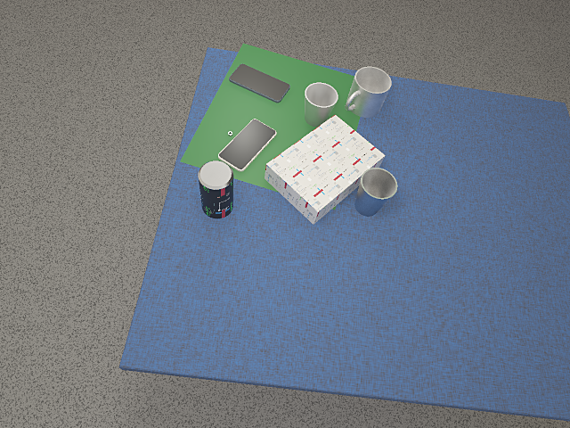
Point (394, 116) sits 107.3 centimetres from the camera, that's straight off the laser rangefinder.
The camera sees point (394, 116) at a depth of 107.3 centimetres.
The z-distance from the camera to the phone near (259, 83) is 106.5 centimetres.
